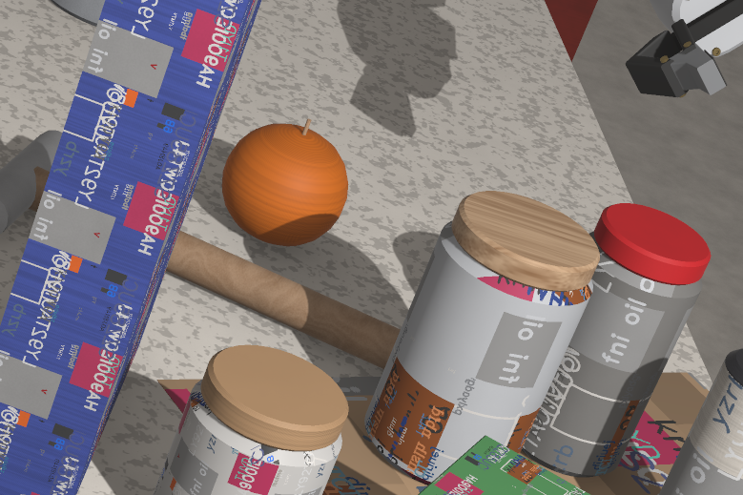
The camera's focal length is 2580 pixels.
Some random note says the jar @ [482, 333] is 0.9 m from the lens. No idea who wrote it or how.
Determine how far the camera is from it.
1.3 m
